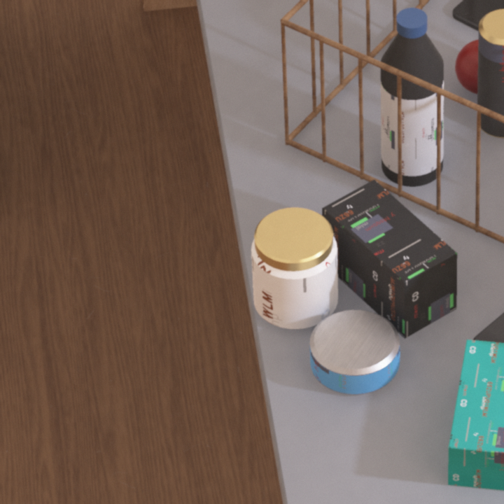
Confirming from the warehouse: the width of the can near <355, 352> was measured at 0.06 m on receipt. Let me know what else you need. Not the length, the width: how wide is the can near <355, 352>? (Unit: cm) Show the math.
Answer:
True size ~ 6.0 cm (from the question)
No estimate is needed, so the answer is 6.0 cm.
